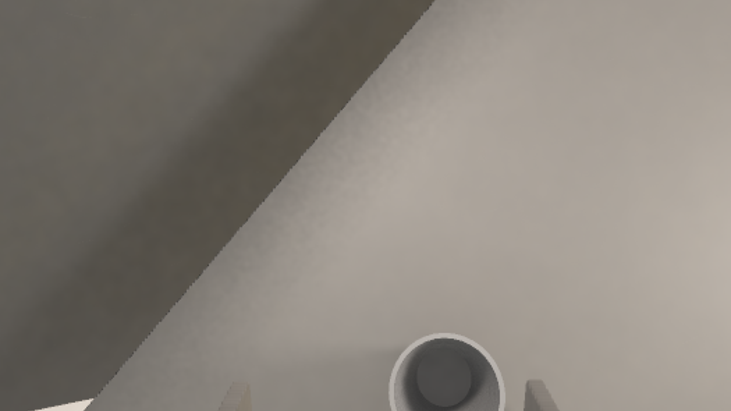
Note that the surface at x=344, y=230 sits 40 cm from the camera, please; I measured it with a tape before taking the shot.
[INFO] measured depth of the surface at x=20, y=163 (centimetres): 43.6
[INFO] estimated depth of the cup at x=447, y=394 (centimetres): 34.8
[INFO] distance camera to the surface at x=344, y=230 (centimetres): 40
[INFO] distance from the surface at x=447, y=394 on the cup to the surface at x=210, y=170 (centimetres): 47.6
